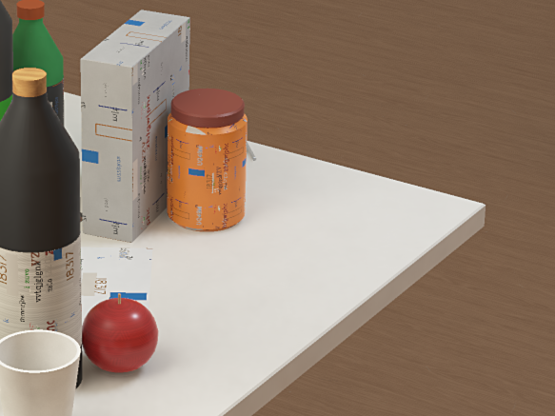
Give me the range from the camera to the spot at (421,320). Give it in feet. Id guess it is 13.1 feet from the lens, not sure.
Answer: approx. 12 feet
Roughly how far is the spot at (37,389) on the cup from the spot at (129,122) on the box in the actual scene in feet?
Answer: approx. 1.5 feet
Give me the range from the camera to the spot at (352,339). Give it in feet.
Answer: approx. 11.8 feet
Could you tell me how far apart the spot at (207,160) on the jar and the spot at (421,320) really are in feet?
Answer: approx. 4.3 feet
